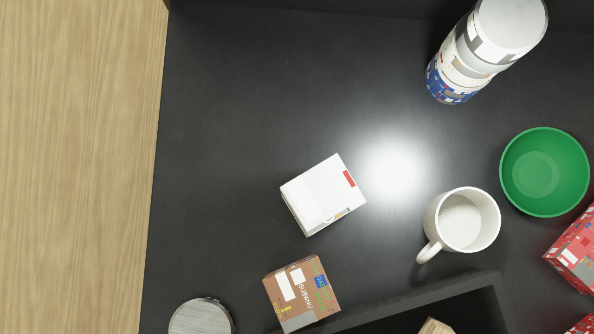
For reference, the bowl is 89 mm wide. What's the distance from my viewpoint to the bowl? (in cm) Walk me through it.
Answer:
Physical span ≈ 8.9 cm (given)
Edge pixels: (504, 150), (584, 193)
Apparent span = √((584 − 504)² + (193 − 150)²) = 91 px
Focal length ≈ 890 px
Distance = focal length × physical span / apparent span = 890 × 8.9 / 91 = 87.0 cm
